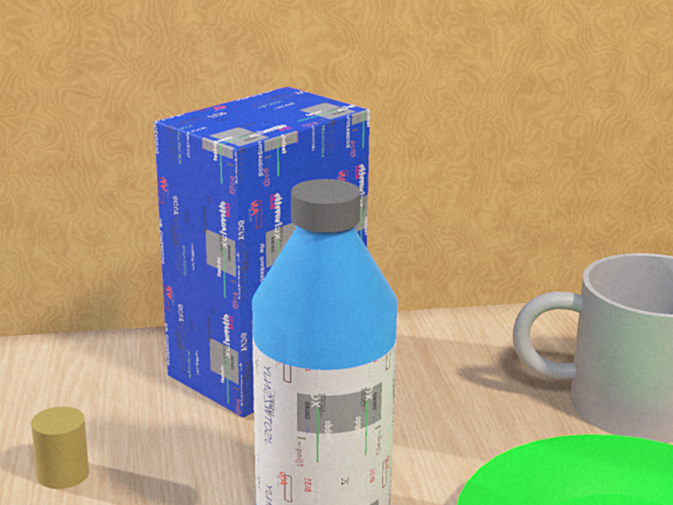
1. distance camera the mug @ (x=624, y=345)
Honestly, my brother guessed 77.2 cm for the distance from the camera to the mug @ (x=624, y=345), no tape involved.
Approximately 62.6 cm.
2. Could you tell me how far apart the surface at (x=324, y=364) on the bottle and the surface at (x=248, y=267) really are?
Approximately 13.8 cm.
